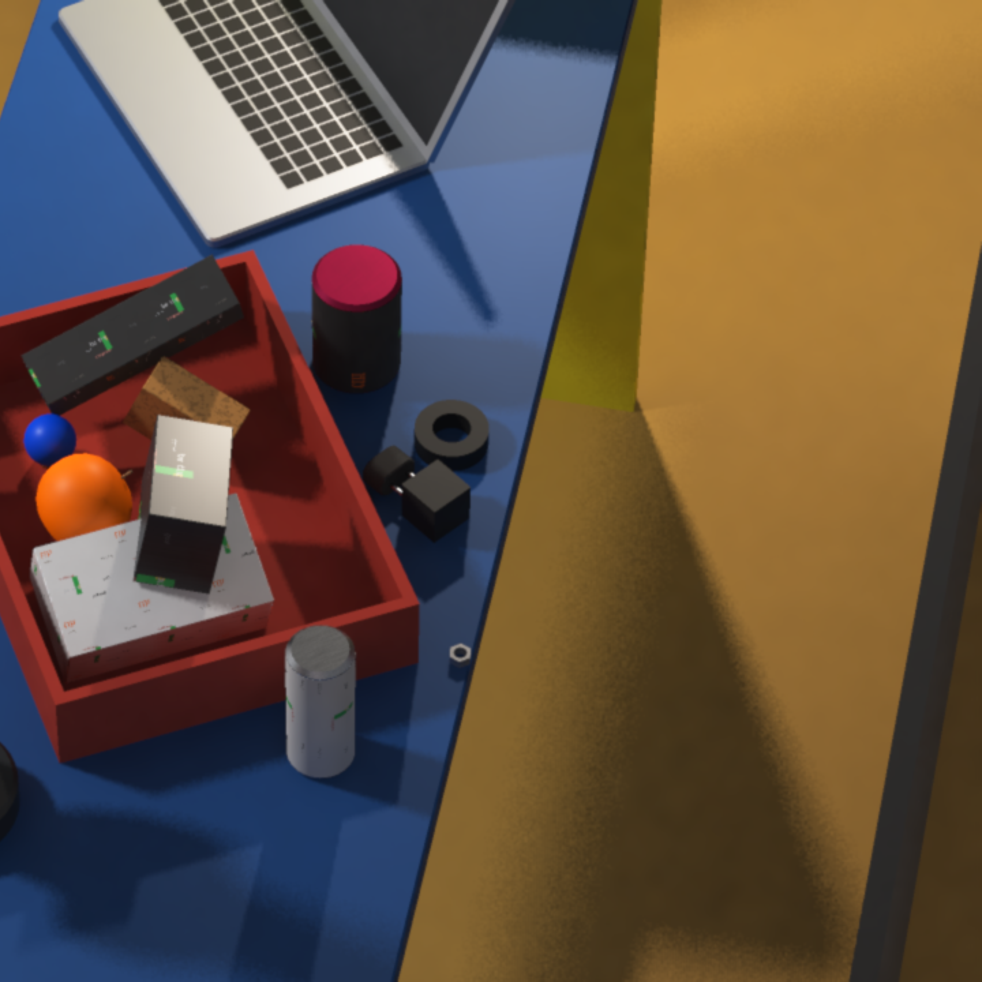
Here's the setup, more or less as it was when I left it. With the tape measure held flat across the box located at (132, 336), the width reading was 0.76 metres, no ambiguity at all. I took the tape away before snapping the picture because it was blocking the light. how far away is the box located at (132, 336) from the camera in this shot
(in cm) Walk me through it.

0.76 metres can't be right, so I'll go by the picture.
True size ~ 5.6 cm
Edges: (117, 306), (149, 366)
Size in the image = sqrt((149 - 117)**2 + (366 - 306)**2) = 68 px
Focal length ~ 5310 px
Depth = focal length * true size / size in the image = 5310 * 5.6 / 68 = 437.3 cm
